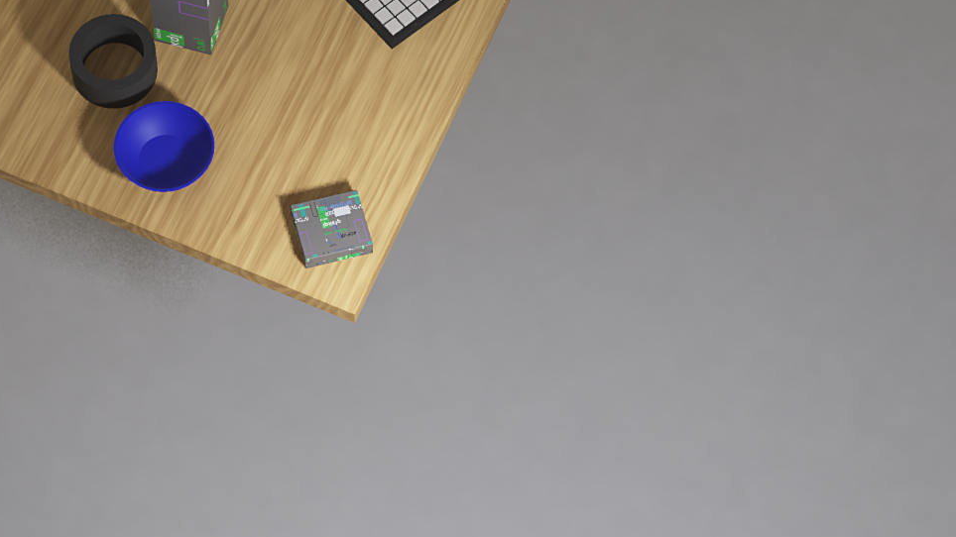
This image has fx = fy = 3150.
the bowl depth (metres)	3.75
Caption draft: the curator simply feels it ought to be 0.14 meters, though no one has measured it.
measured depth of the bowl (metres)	3.75
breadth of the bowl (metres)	0.12
